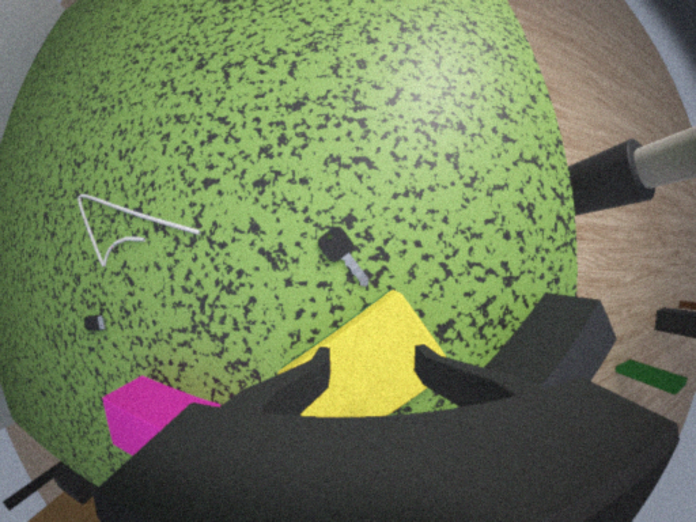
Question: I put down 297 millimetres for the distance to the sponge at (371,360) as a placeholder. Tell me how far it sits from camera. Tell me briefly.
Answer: About 180 millimetres.

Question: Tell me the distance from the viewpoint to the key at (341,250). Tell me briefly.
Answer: 207 millimetres or so.

